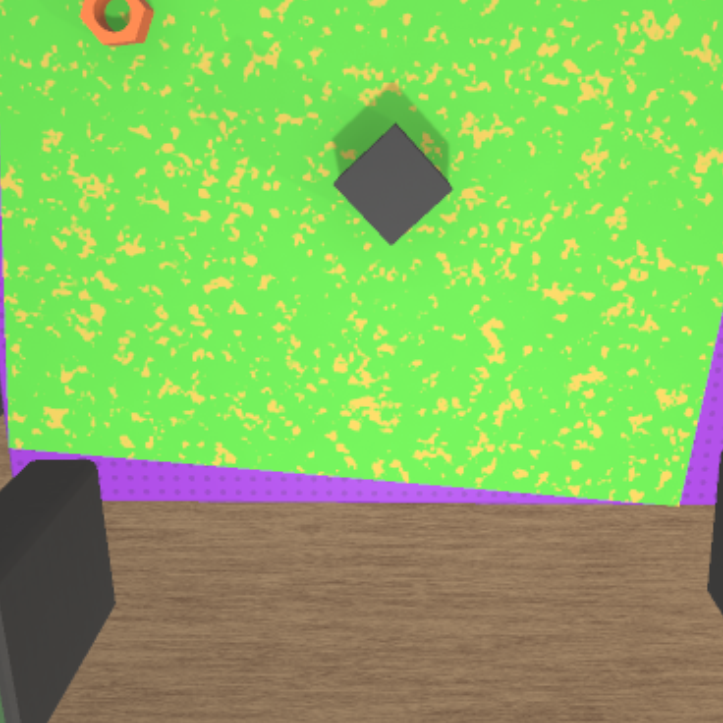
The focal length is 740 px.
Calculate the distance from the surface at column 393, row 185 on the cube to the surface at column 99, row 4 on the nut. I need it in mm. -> 157 millimetres
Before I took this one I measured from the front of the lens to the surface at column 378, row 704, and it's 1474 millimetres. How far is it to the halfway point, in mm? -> 737 millimetres
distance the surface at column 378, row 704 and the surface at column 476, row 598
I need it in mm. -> 295 millimetres
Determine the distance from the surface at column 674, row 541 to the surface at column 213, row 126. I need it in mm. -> 1250 millimetres
